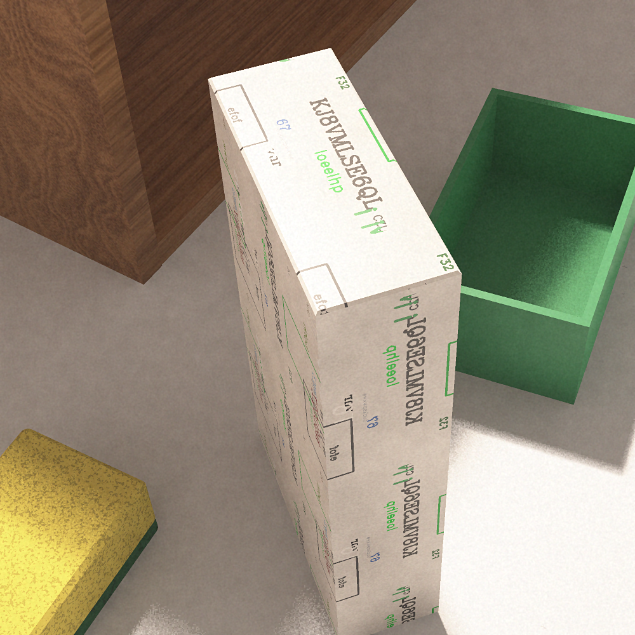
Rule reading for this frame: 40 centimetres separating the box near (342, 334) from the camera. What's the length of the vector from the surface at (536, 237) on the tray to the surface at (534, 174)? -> About 5.2 centimetres.
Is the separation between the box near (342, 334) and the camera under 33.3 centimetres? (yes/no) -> No.
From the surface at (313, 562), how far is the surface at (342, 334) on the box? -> About 21.6 centimetres.
